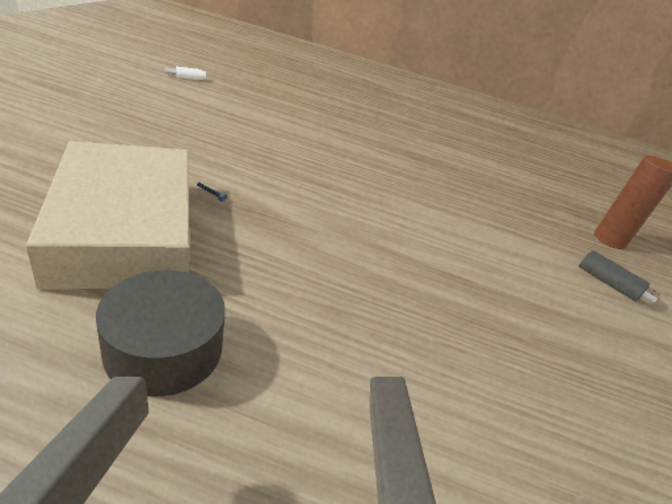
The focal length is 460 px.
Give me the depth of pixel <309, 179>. ~34.3 centimeters
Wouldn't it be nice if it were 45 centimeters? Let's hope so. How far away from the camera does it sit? ~34.3 centimeters
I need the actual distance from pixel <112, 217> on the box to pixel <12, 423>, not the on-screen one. ~9.6 centimeters
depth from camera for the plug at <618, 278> ~30.4 centimeters
